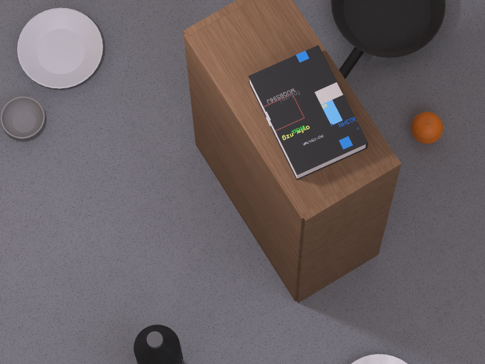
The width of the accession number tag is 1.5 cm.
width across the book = 14 cm
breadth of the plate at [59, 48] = 18 cm
